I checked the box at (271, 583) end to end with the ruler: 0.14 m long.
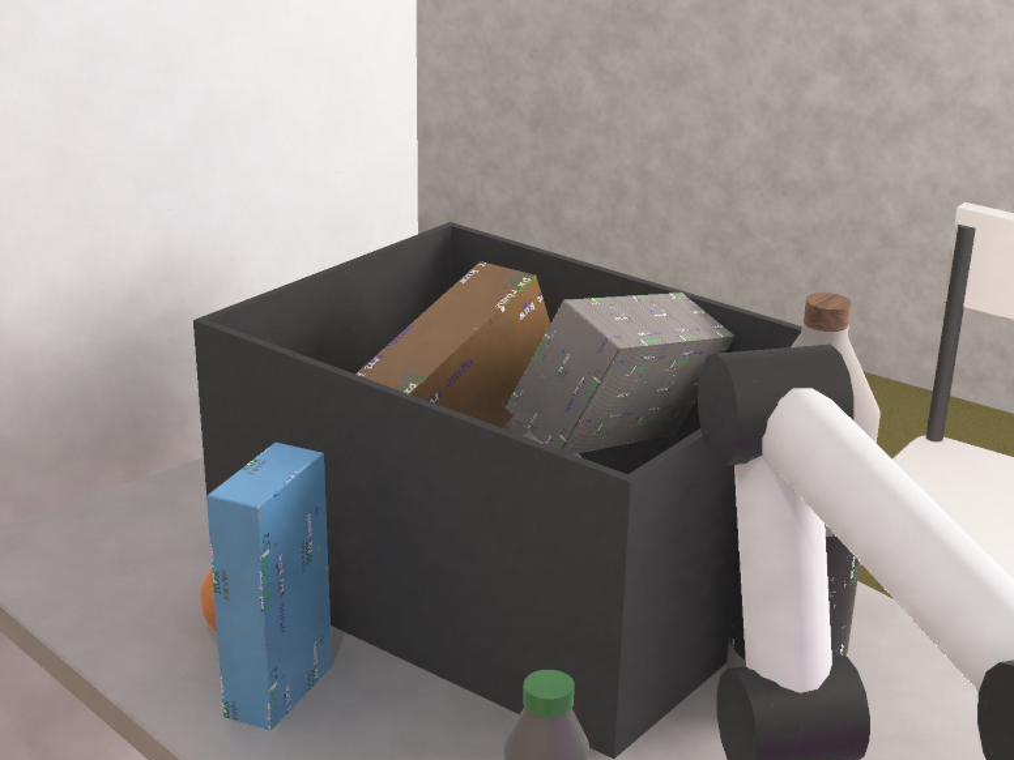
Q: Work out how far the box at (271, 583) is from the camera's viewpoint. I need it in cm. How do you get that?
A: Physical size = 14.0 cm (given)
Edge pixels: (264, 451), (275, 725)
Size in the image = sqrt((275 - 264)^2 + (725 - 451)^2) = 274 px
Focal length: about 1640 px
Depth = focal length * physical size / size in the image = 1640 * 14.0 / 274 = 83.8 cm
